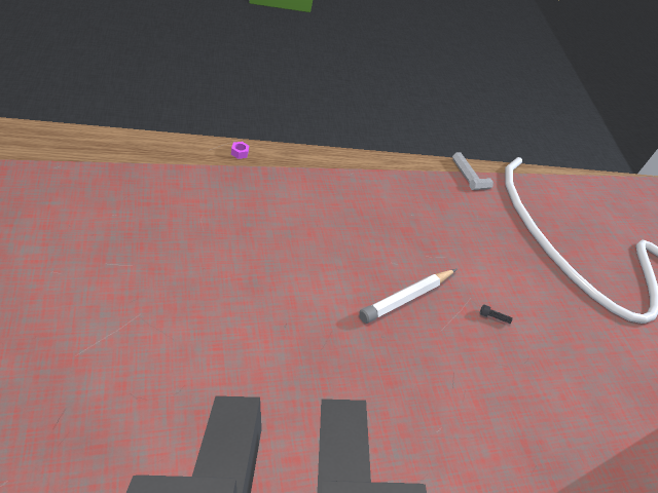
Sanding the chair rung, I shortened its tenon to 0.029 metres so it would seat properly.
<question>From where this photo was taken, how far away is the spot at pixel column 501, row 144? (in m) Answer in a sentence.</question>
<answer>The camera is separated from the spot at pixel column 501, row 144 by 1.74 metres.</answer>
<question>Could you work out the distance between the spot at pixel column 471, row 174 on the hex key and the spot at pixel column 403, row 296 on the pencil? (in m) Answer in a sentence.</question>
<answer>Going straight from the spot at pixel column 471, row 174 on the hex key to the spot at pixel column 403, row 296 on the pencil covers 0.16 metres.</answer>
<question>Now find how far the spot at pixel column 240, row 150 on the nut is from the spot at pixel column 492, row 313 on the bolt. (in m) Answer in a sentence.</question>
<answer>The Euclidean distance from the spot at pixel column 492, row 313 on the bolt to the spot at pixel column 240, row 150 on the nut measures 0.23 metres.</answer>
